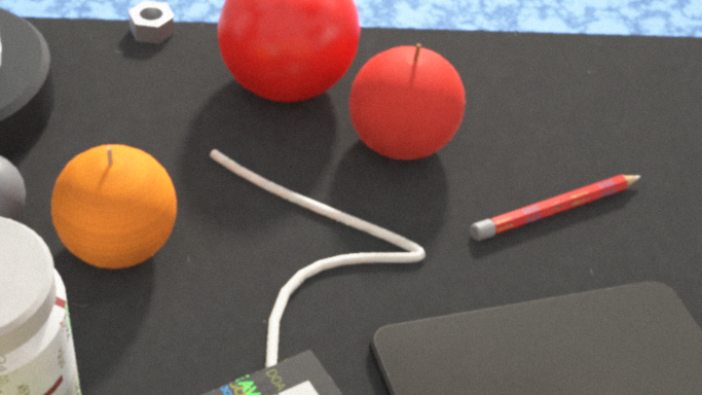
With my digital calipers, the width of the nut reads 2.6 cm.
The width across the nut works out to 2.6 cm.
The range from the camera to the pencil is 47.9 cm.
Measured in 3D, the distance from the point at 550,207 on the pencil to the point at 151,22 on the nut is 25.5 cm.
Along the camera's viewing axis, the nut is 57.1 cm out.
